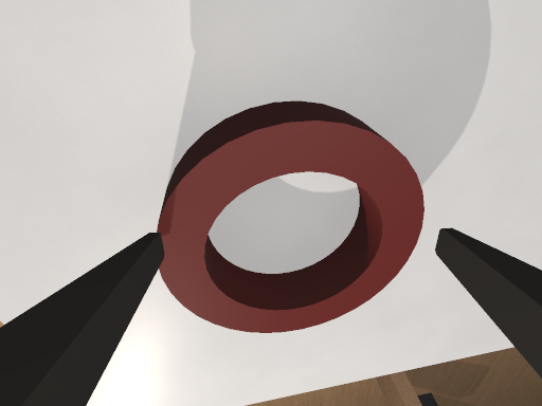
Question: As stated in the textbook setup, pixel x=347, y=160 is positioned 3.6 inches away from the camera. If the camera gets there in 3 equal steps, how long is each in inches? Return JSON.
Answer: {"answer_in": 1.2}

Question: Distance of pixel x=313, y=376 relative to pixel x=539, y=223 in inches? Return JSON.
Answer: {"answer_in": 6.5}

